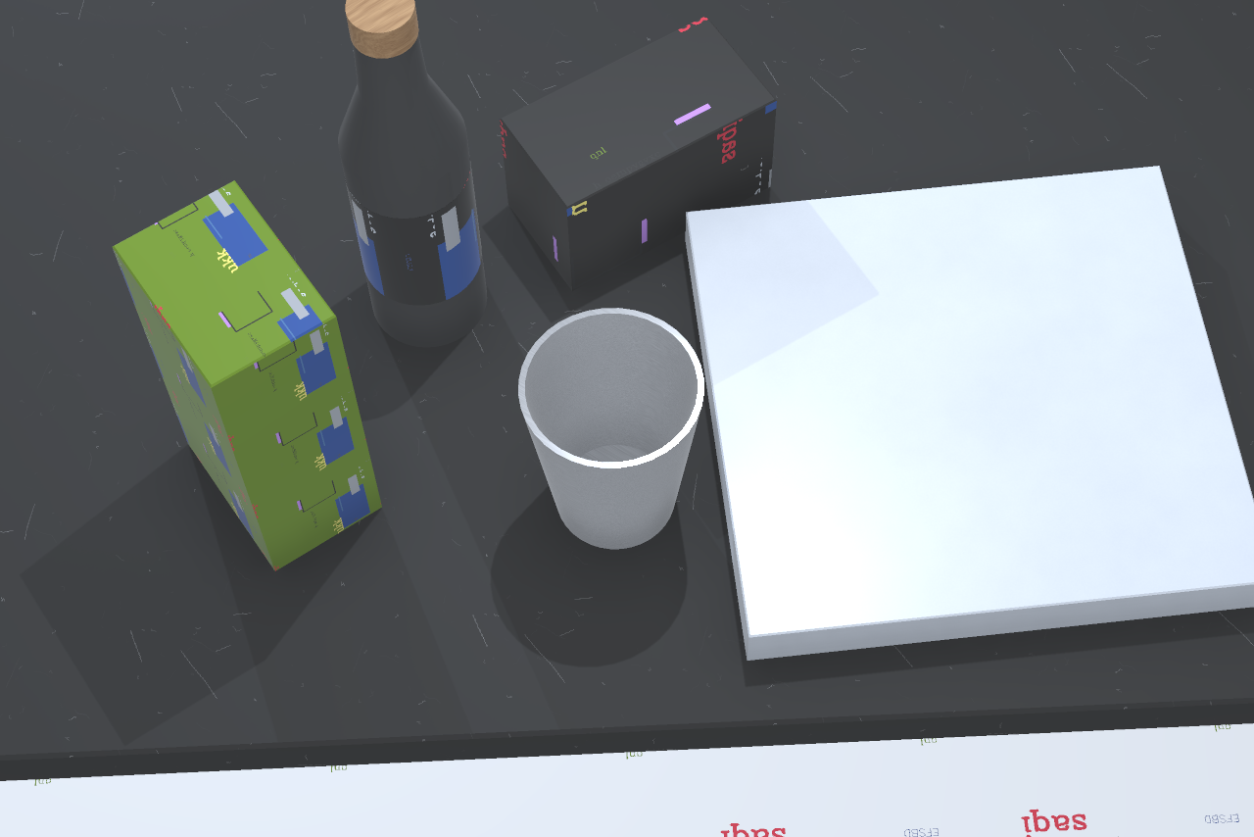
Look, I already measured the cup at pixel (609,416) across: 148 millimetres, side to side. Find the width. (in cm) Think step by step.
Physical size ≈ 14.8 cm (your figure)
No estimate is needed, so the answer is 14.8 cm.
